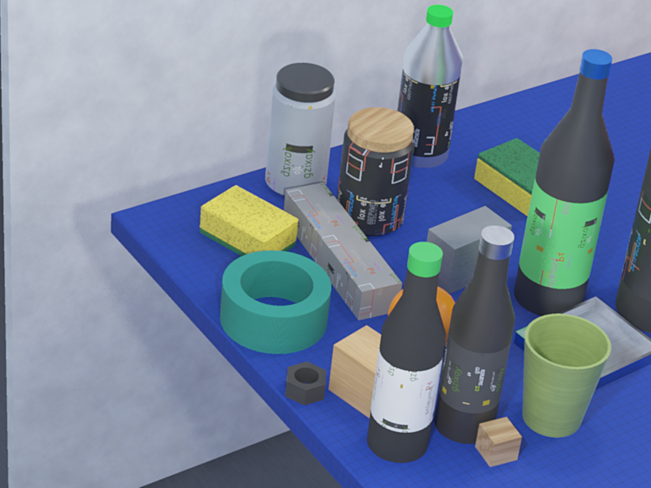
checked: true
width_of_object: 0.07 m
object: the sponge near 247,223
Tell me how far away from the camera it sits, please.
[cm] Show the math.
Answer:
Physical size ≈ 7.0 cm (your figure)
Edge pixels: (234, 251), (262, 199)
Size in pixels = √((262 − 234)² + (251 − 199)²) = 59 px
Focal length ≈ 1860 px
Distance from the camera = focal length × physical size ÷ size in pixels = 1860 × 7.0 ÷ 59 = 220.7 cm
